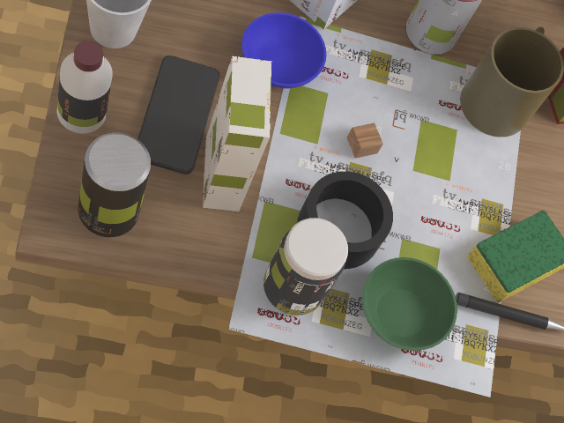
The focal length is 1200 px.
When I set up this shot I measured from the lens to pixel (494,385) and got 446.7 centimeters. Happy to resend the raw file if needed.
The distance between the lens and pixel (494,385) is 446.7 centimeters.
